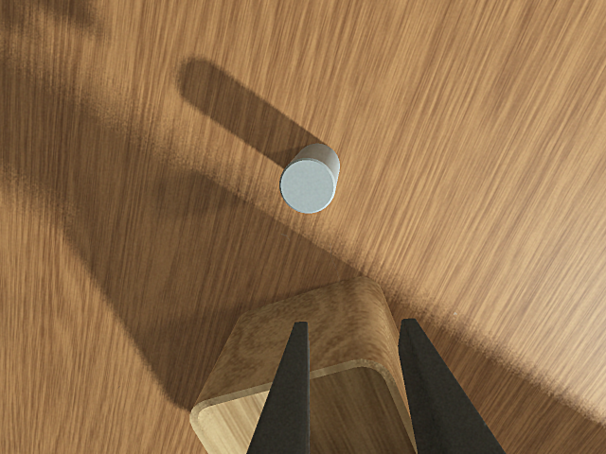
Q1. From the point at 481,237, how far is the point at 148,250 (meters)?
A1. 0.209 meters

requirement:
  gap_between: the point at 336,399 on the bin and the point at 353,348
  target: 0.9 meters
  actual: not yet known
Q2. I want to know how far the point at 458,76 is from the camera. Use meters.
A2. 0.201 meters

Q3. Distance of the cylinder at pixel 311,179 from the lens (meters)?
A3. 0.177 meters

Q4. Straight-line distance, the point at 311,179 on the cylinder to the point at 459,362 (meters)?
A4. 0.171 meters

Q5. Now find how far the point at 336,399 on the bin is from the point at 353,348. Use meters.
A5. 0.118 meters

